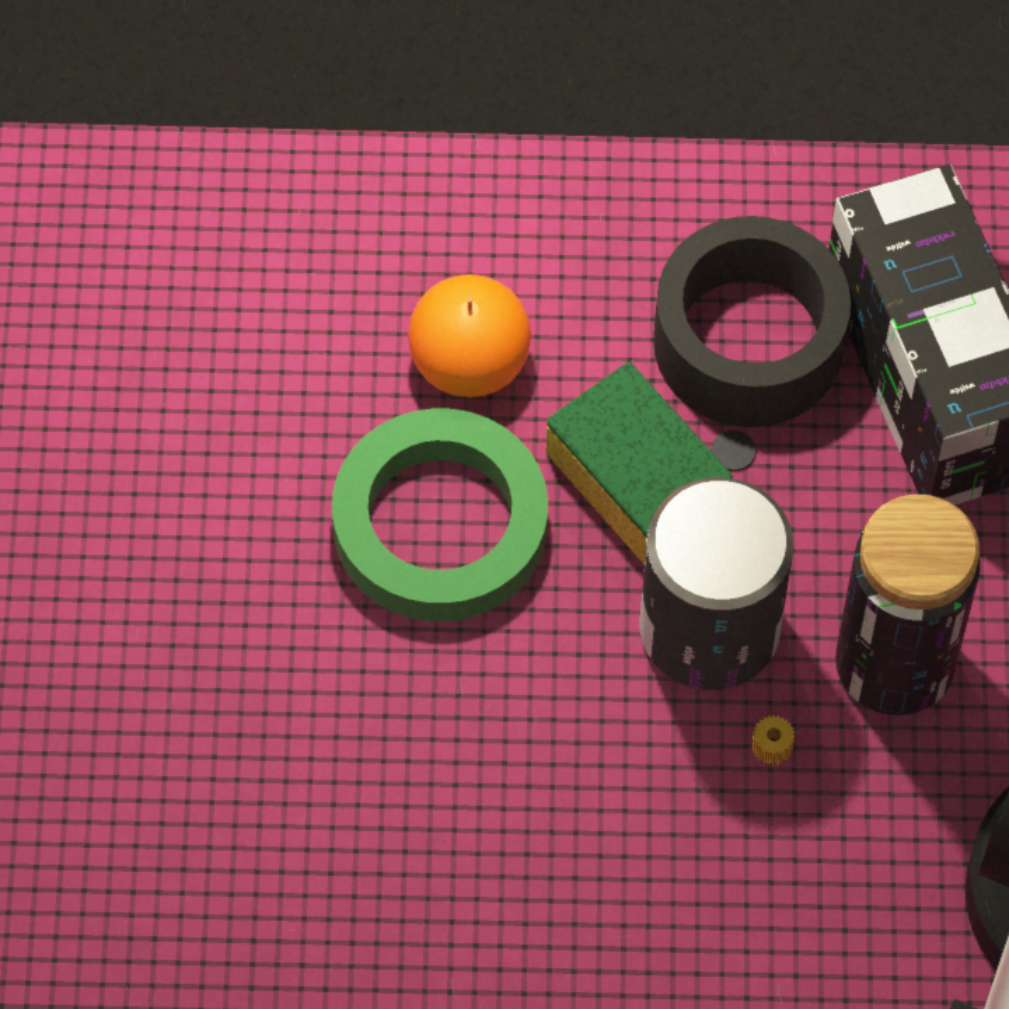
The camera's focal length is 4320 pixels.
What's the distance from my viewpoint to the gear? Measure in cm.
223cm
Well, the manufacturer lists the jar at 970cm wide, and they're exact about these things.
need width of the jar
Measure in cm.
Roughly 6cm. The 970cm figure must have the wrong number or unit.
